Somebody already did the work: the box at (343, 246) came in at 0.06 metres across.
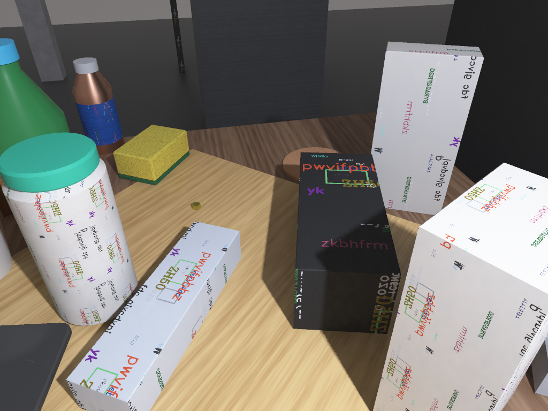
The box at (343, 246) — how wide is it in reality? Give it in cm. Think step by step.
Physical span = 6.0 cm (as stated)
There's nothing to calculate: the width is 6.0 cm.
